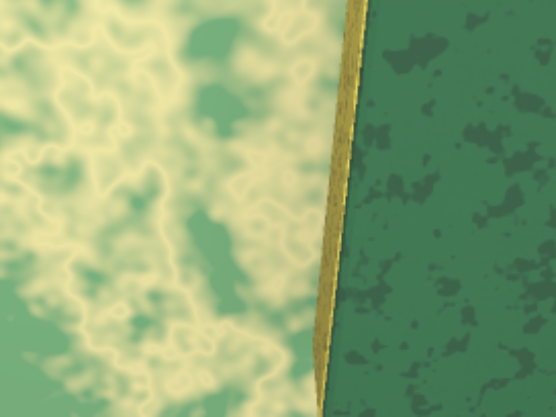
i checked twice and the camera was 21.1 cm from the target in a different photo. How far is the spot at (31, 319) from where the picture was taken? Approx. 18 cm
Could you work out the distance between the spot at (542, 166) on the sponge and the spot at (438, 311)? Approx. 2.6 cm
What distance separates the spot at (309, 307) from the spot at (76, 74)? Approx. 6 cm
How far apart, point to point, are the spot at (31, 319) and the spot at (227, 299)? Approx. 3.8 cm
